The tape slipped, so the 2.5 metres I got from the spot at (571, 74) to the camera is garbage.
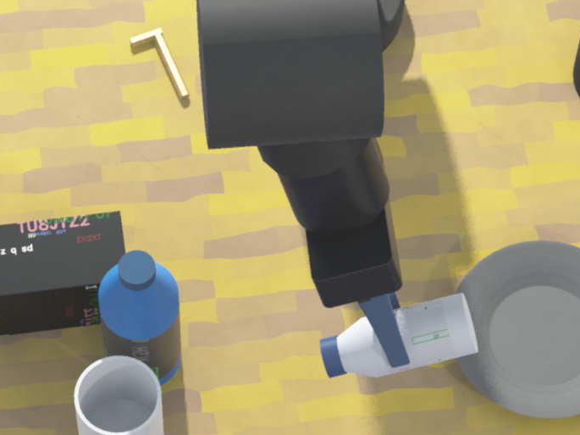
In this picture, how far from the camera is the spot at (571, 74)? Its depth is about 2.4 metres.
